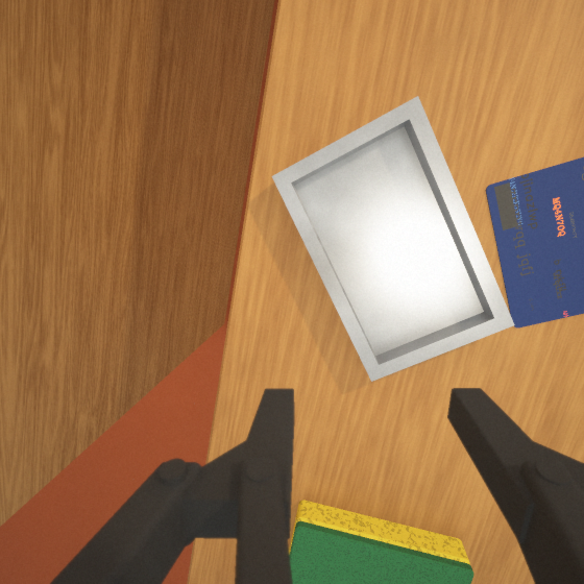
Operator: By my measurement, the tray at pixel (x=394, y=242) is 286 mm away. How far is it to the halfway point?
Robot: That would be 143 mm.
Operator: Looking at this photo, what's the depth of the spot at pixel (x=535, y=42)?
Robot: It's 251 mm away.
